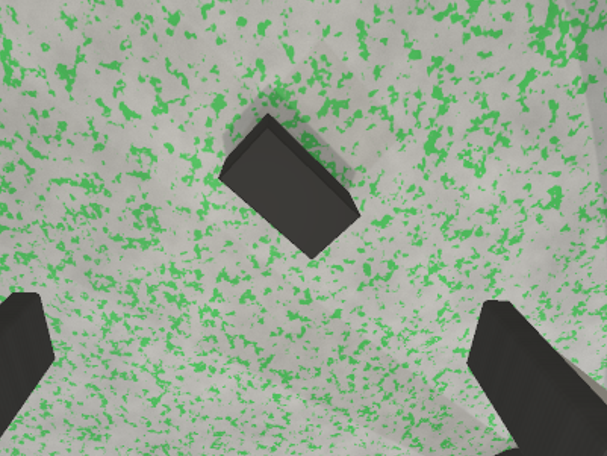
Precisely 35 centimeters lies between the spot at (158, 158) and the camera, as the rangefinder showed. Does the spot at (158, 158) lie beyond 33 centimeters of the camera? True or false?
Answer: true
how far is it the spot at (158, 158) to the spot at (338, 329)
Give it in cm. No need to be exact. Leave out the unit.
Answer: 24
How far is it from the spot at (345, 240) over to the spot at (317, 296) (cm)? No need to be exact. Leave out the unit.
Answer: 7
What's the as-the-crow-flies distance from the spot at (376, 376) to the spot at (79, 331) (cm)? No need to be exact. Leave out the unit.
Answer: 32
